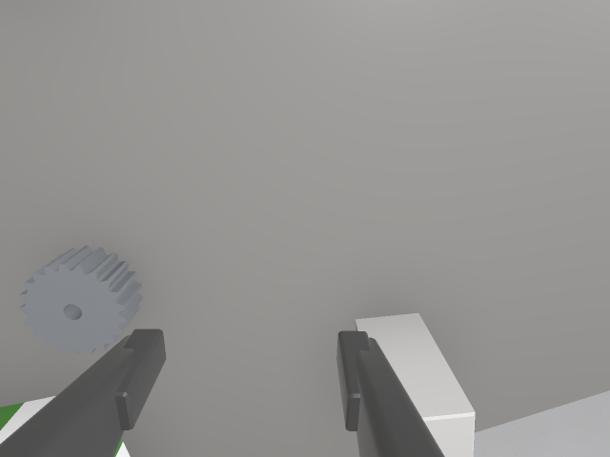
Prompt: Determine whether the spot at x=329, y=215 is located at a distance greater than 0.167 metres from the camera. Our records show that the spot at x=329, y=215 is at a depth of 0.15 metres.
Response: No.

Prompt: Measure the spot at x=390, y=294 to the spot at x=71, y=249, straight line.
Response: Approximately 0.122 metres.

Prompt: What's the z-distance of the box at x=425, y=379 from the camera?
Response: Approximately 0.127 metres.

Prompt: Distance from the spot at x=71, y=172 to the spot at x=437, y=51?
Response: Approximately 0.131 metres.

